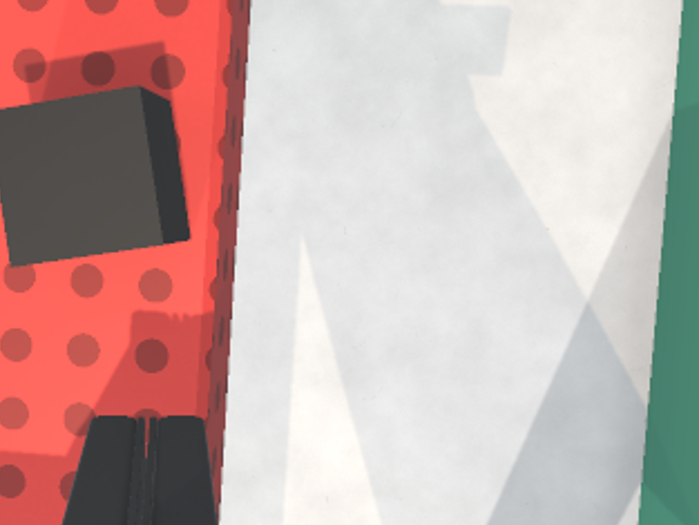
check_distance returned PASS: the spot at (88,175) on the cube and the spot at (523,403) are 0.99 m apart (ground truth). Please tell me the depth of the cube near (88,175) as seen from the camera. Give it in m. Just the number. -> 0.201
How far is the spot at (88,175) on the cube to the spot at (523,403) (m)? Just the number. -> 0.99
